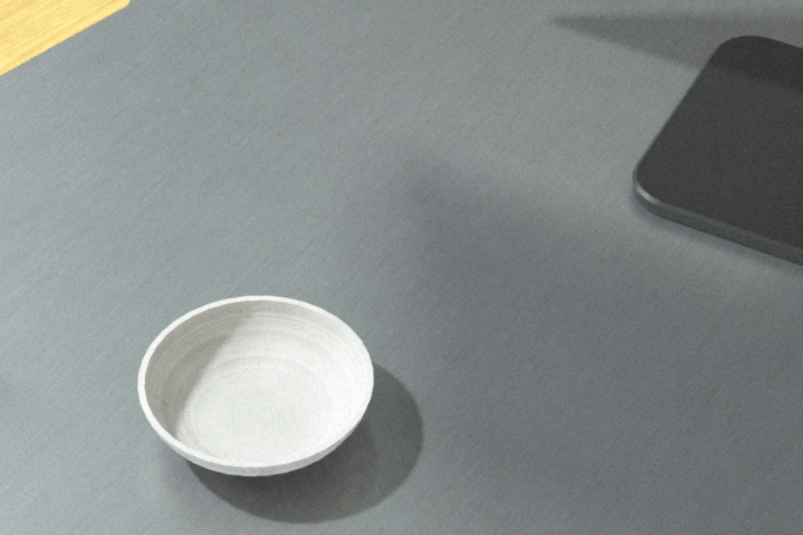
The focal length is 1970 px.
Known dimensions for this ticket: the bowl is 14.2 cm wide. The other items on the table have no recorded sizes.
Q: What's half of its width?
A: 7.1 cm
